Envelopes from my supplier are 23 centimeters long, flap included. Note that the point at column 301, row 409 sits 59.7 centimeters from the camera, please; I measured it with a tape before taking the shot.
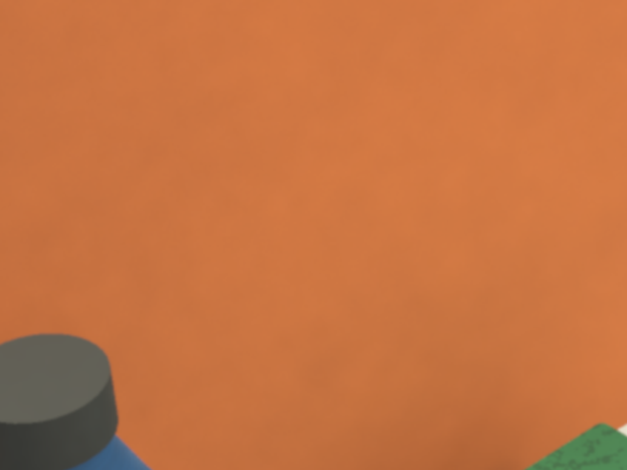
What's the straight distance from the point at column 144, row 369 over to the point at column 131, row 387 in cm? 0.6 cm
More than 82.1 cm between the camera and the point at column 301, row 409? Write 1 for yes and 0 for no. 0
